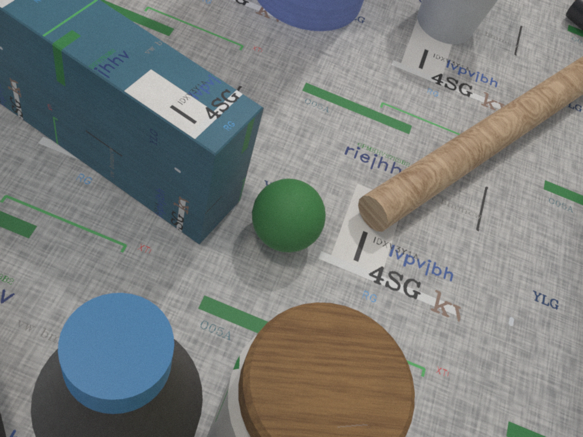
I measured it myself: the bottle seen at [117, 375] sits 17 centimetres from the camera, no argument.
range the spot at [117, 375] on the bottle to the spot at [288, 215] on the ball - 19.2 centimetres
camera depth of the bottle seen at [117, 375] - 17 centimetres
